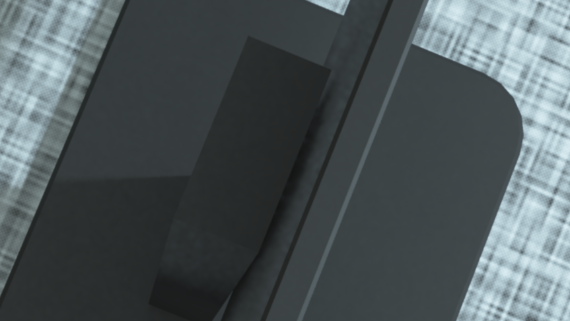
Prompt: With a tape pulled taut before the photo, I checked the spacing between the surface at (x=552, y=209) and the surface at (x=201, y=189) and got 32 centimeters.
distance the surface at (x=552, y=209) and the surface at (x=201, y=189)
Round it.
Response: 32 centimeters

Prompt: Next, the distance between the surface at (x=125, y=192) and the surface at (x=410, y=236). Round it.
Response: ~11 centimeters

